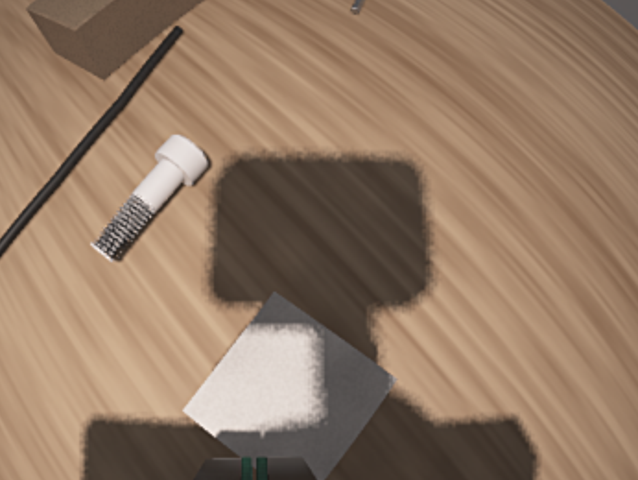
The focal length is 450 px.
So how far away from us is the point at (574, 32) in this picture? Around 183 mm.
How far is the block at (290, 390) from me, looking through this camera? Close to 87 mm.
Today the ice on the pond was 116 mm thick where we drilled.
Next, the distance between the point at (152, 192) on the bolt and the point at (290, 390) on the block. They're about 74 mm apart.
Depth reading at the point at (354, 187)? 142 mm or so.
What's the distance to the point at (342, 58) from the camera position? Roughly 165 mm from the viewpoint.
